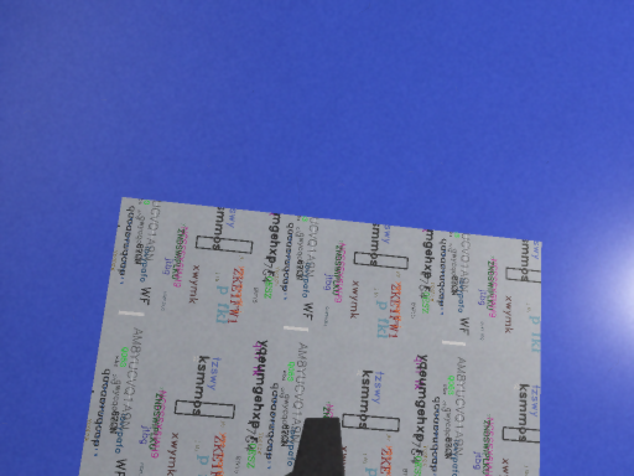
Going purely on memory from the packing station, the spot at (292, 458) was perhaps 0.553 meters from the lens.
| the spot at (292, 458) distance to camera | 0.405 meters |
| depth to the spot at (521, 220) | 0.455 meters |
